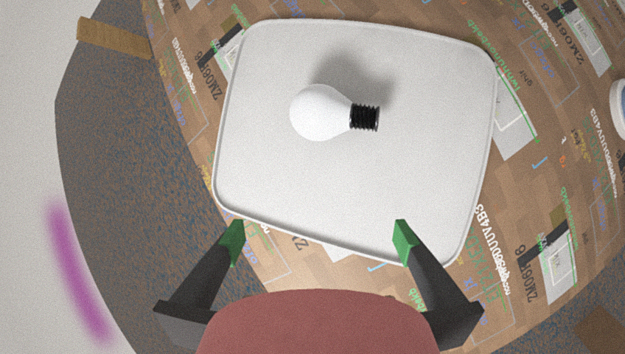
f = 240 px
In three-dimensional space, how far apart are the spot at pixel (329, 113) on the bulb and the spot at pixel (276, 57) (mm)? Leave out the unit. 127
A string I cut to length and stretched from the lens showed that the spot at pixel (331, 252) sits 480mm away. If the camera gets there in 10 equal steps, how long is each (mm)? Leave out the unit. 48
